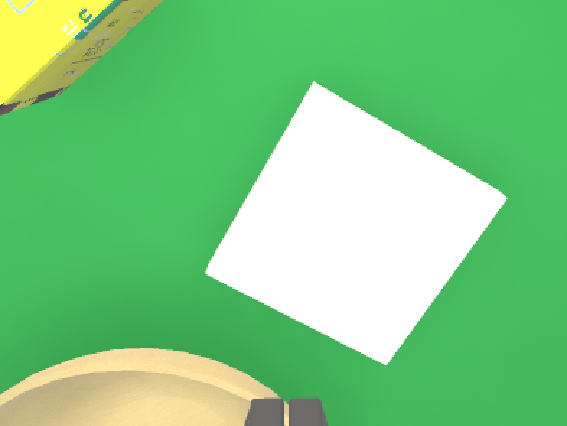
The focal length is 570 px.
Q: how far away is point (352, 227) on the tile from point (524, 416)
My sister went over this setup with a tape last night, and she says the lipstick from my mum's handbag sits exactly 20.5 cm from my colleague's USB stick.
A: roughly 12.4 cm
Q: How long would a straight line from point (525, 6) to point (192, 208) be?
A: roughly 14.2 cm
